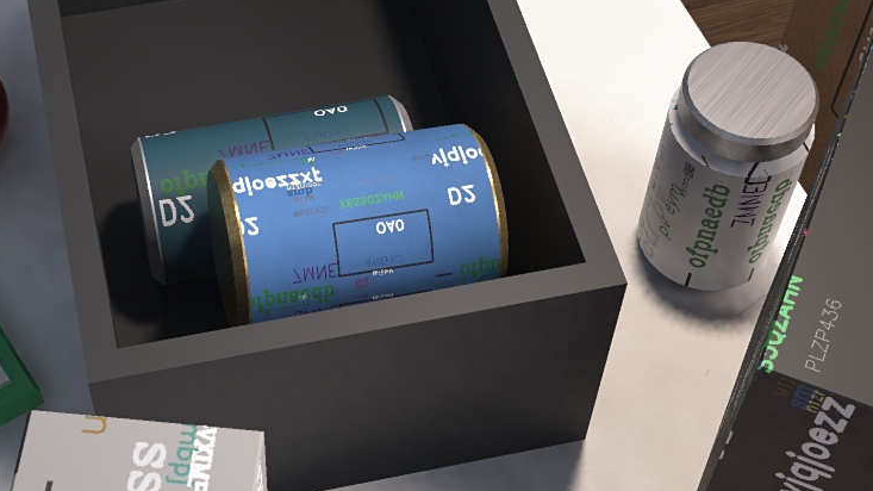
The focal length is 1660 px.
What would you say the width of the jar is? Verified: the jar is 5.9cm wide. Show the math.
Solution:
Actual size ≈ 5.9 cm (as stated)
There's nothing to calculate: the width is 5.9 cm.
